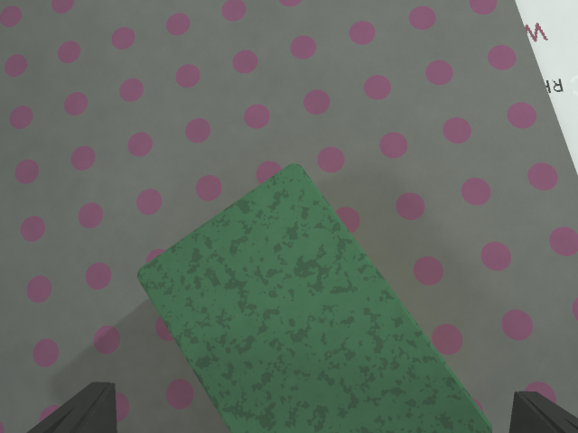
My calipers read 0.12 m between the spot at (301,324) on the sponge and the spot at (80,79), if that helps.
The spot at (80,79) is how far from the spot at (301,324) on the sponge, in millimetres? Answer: 120 millimetres
